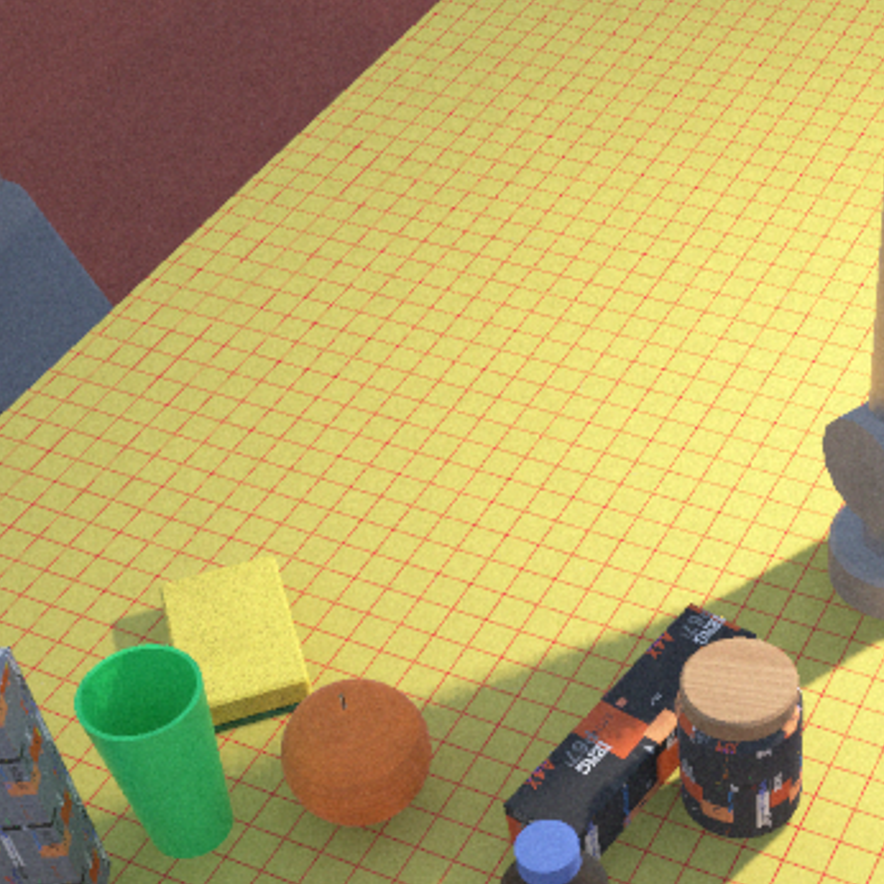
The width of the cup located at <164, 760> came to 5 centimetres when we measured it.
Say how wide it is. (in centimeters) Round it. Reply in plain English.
The stated value is 5 centimetres.
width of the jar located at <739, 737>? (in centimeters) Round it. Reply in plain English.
6 centimetres wide.
